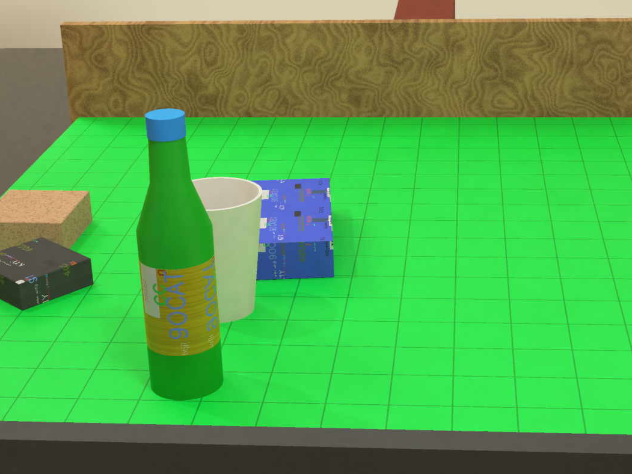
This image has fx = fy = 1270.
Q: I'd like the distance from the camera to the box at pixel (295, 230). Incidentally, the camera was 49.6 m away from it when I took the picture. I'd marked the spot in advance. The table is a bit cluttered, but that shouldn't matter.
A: I think there's been a mix-up: it looks like 49.6 inches, not 49.6 m.
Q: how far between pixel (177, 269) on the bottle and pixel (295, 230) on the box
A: About 11.3 inches.
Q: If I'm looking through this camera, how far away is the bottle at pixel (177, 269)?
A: About 38.9 inches.
